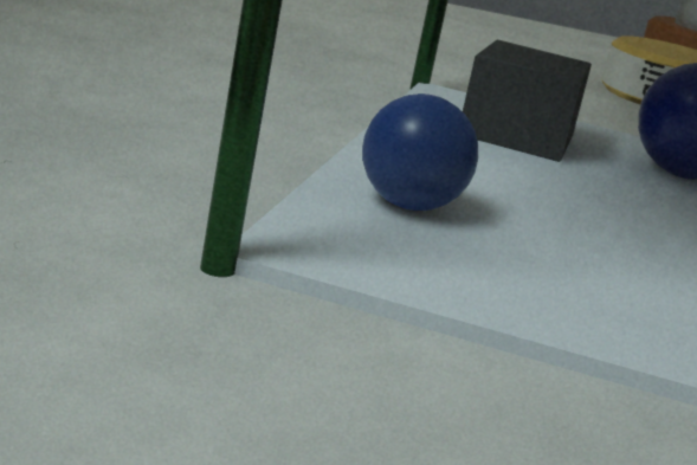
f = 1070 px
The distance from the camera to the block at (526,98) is 0.499 metres.
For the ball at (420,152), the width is 0.041 metres.
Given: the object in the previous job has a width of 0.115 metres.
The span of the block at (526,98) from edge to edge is 0.053 metres.
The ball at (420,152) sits 0.37 metres from the camera.
